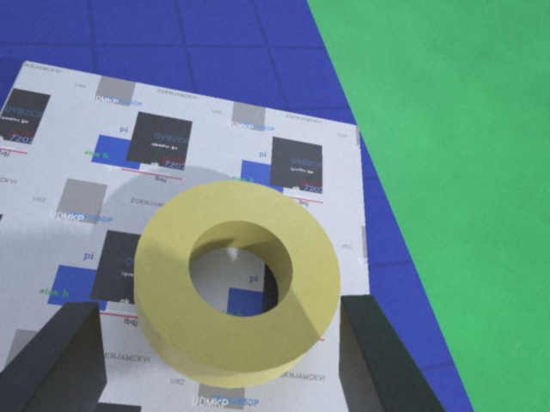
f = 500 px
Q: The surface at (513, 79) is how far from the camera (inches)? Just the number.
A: 12
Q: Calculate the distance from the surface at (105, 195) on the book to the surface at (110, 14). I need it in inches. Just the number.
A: 4.9
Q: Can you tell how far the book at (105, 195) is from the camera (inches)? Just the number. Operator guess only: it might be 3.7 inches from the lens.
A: 6.9
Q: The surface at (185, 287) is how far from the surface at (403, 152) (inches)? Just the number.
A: 5.8
